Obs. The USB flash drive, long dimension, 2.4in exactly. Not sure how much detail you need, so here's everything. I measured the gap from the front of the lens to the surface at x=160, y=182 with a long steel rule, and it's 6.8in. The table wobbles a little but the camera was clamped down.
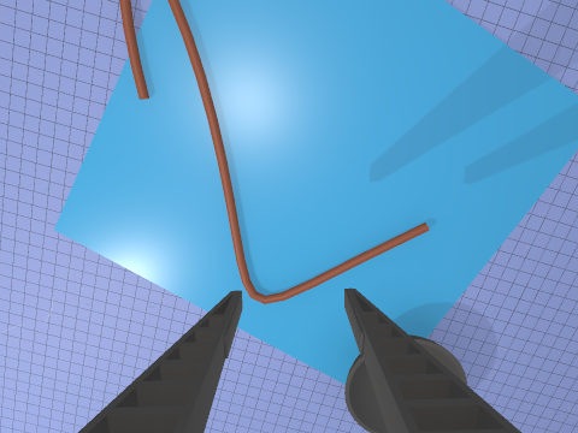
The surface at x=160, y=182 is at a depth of 6.8in.
